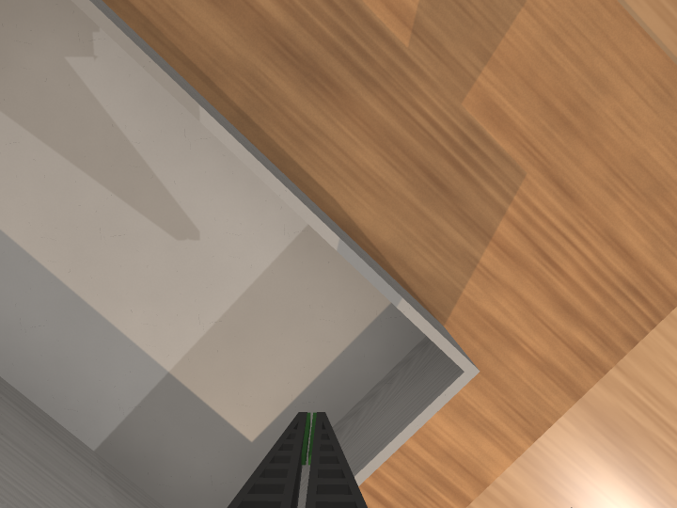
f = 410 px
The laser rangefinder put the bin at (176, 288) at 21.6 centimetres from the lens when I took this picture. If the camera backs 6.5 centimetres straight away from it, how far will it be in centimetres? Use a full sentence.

Going by the figure you gave, it's 28.1 centimetres.

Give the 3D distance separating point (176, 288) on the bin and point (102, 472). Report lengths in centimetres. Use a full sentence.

Measured point to point, point (176, 288) on the bin and point (102, 472) are 10.9 centimetres apart.

